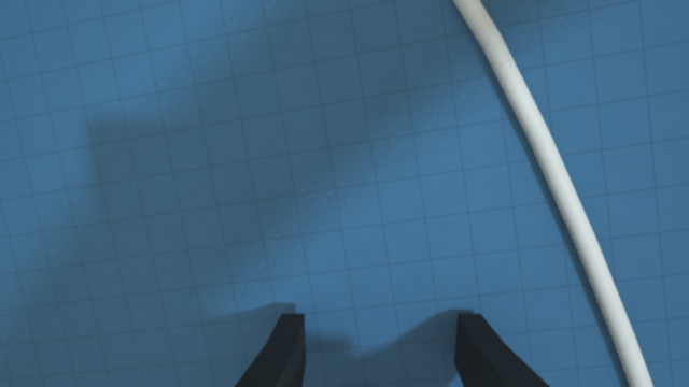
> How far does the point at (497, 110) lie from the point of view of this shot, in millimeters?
Maybe 122mm.
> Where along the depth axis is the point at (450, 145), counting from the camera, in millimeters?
Depth: 125mm.
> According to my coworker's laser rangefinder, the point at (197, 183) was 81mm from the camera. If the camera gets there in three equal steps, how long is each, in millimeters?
That would be 27mm.
